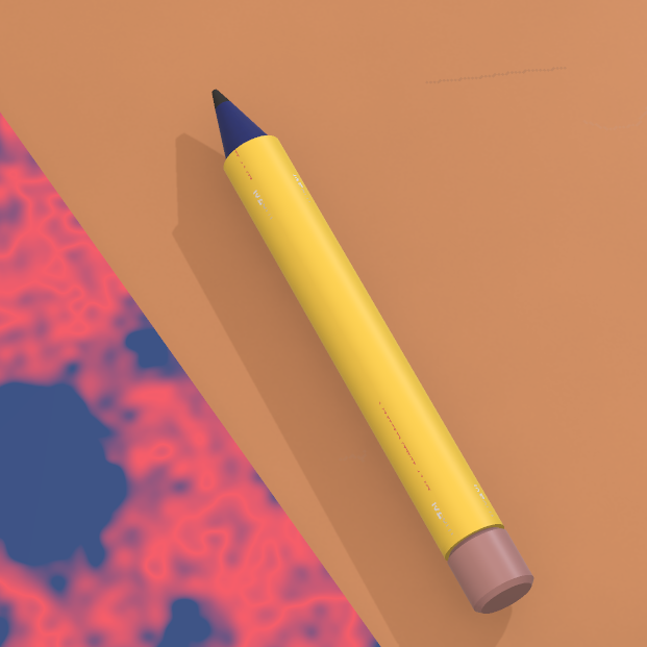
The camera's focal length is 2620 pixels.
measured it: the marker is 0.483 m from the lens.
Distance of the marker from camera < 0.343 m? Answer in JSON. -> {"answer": false}
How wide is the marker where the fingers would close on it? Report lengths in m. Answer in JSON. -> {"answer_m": 0.012}
